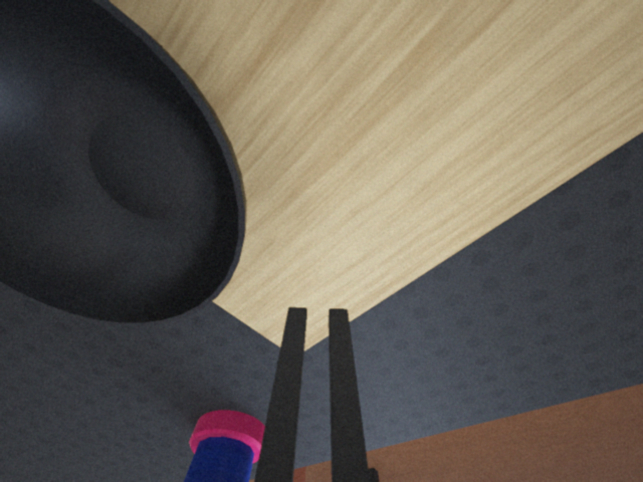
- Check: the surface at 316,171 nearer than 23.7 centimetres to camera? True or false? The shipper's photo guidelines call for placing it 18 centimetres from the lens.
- true
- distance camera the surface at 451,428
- 30.2 centimetres
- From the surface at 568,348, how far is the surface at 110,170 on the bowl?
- 40.5 centimetres
